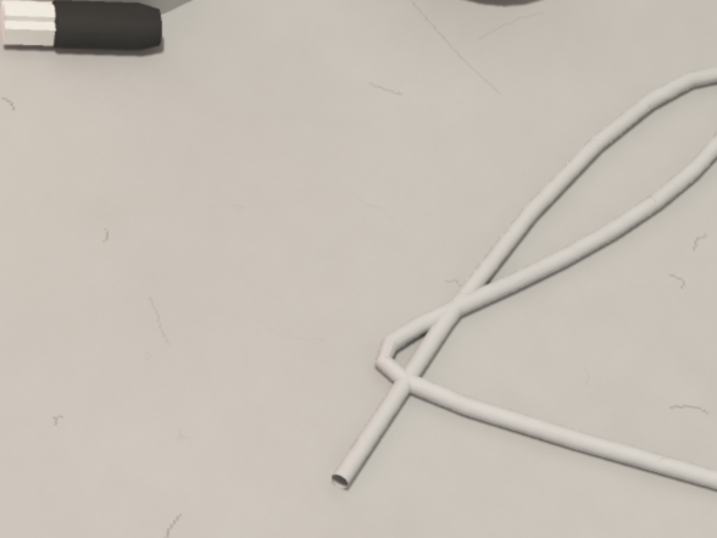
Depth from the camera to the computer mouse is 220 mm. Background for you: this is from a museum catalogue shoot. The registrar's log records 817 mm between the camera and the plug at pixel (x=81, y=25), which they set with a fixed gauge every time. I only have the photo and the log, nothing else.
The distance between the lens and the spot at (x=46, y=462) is 714 mm.
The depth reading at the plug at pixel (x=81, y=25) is 817 mm.
